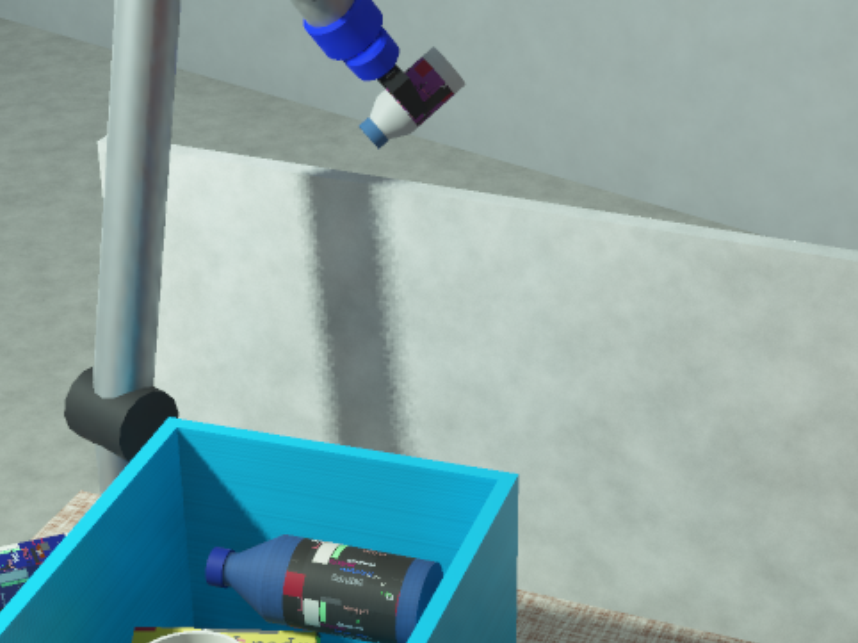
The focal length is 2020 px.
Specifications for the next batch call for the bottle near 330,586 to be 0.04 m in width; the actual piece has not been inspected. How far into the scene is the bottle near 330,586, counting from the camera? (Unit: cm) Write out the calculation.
Actual span ≈ 6.6 cm
Opposite edges: (313, 630), (329, 542)
Span in the image = sqrt((329 - 313)^2 + (630 - 542)^2) = 89 px
Distance = focal length * actual span / span in the image = 2020 * 6.6 / 89 = 149.8 cm
